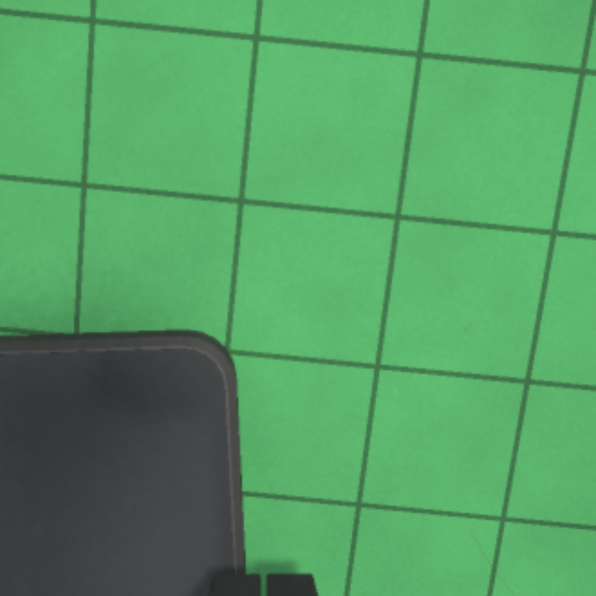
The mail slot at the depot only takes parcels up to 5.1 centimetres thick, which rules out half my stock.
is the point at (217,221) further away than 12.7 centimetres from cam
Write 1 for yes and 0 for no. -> 1
